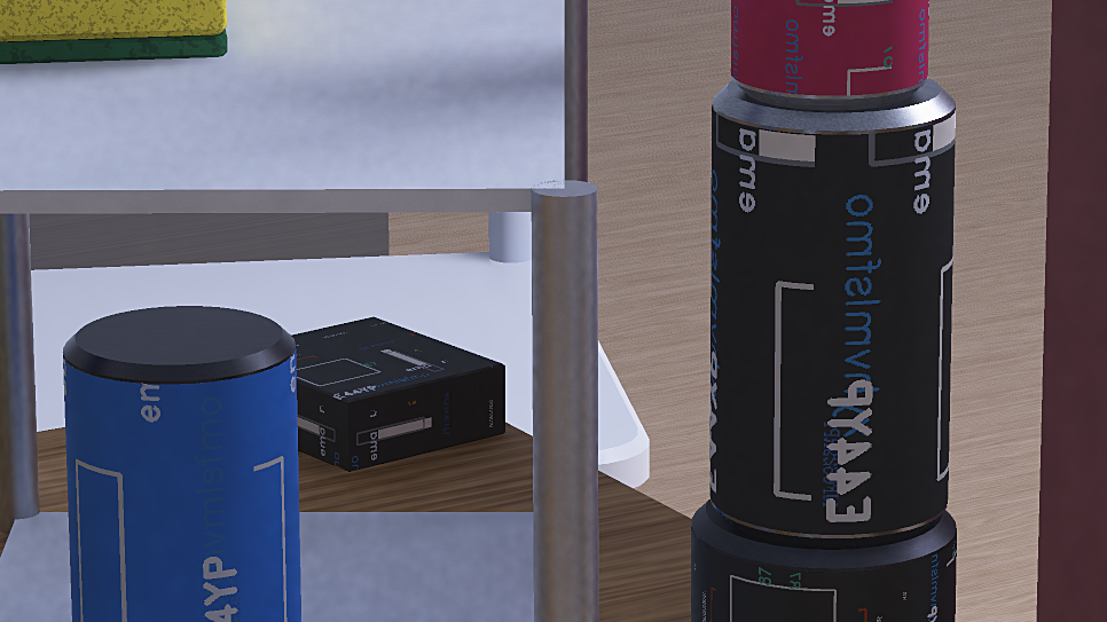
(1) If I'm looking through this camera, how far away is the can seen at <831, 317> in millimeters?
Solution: ~1122 mm
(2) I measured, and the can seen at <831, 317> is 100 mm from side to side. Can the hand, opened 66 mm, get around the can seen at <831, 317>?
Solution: no
